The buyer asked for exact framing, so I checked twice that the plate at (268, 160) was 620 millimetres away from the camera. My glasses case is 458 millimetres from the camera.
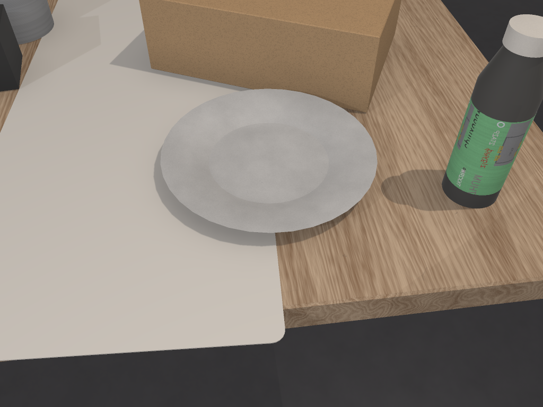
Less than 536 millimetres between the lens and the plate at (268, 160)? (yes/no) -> no
